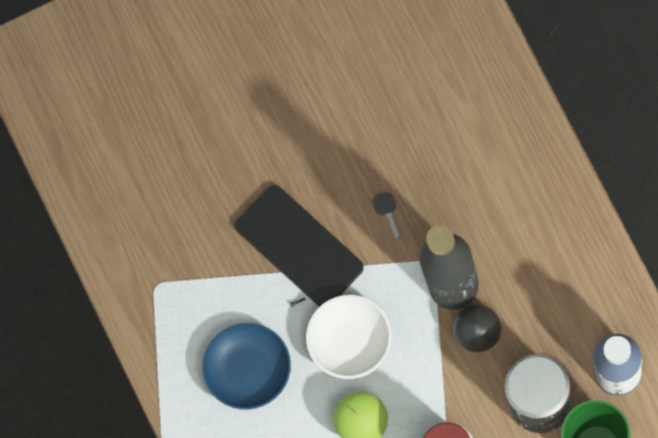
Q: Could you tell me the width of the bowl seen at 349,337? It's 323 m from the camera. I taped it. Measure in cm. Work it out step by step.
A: 323 m can't be right, so I'll go by the picture.
Depth ≈ 323.2 cm
Edge pixels: (310, 324), (388, 350)
Span in pixels = √((388 − 310)² + (350 − 324)²) = 82 px
Focal length ≈ 2740 px
Real span = depth × span in pixels / focal length = 323.2 × 82 / 2740 = 9.7 cm
